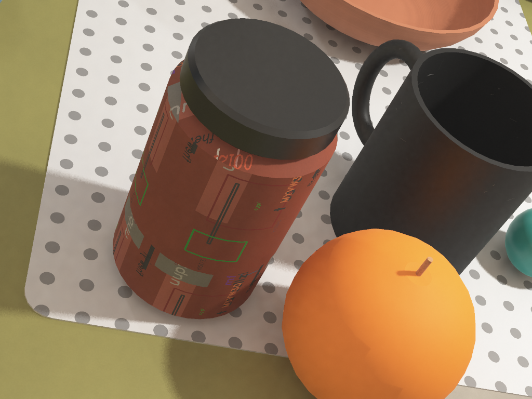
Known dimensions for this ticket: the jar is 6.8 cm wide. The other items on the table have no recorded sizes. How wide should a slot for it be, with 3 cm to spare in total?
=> 9.8 cm
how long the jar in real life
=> 13.4 cm
